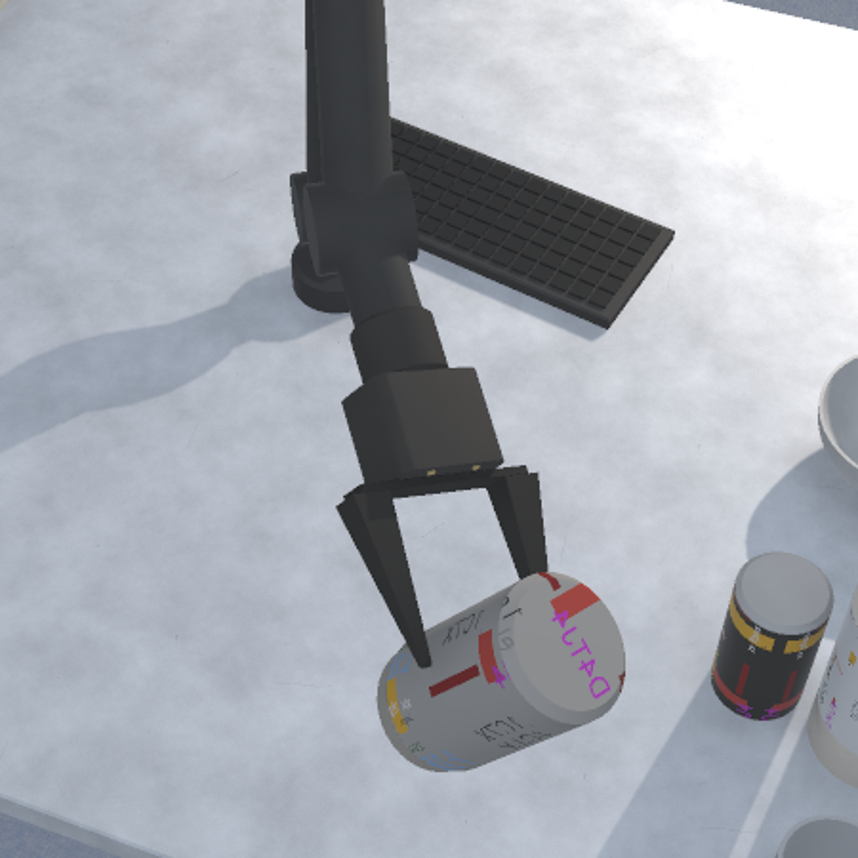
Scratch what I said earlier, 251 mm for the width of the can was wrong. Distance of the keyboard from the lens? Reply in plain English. The camera is 1515 mm from the keyboard.
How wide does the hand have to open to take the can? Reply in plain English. Probably around 63 mm.
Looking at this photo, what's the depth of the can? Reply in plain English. Around 1129 mm.
